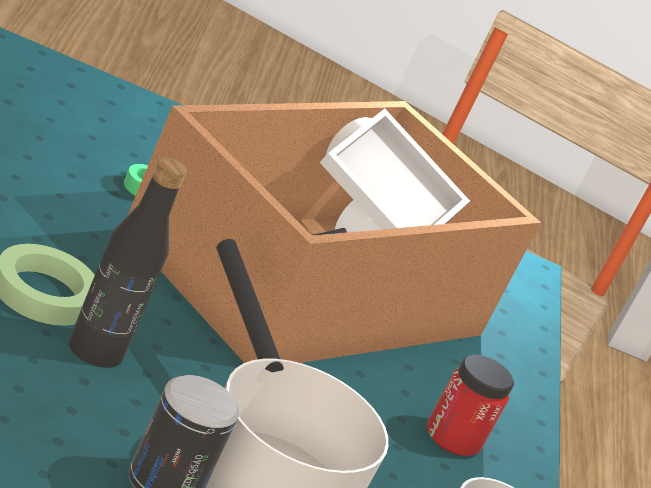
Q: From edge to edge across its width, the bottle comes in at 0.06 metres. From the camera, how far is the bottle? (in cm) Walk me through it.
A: Real size = 6.0 cm (your figure)
Endpoints: (105, 250), (159, 273)
Size in the image = √((159 - 105)² + (273 - 250)²) = 59 px
Focal length ≈ 1900 px
Depth = focal length · real size / size in the image = 1900 · 6.0 / 59 = 193.2 cm
